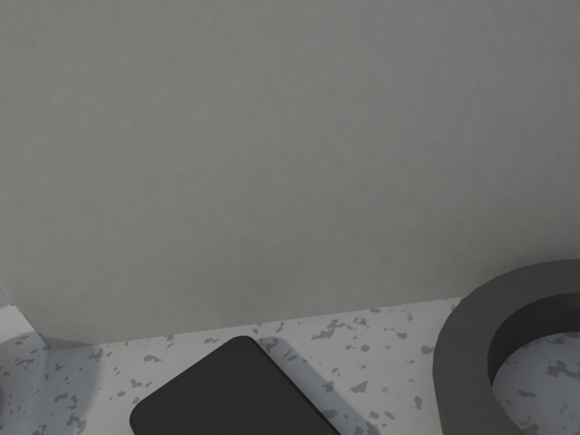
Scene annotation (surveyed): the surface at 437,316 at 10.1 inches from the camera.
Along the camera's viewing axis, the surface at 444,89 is 7.9 inches out.
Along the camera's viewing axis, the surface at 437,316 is 10.1 inches out.
